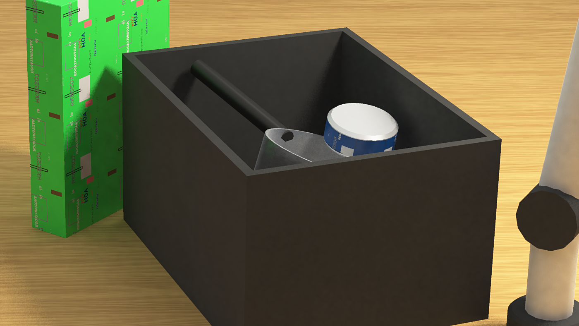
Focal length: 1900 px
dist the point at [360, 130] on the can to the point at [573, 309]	1.1 ft
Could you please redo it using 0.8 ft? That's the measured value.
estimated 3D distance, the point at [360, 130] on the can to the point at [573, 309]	0.8 ft
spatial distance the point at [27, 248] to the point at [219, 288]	0.8 ft
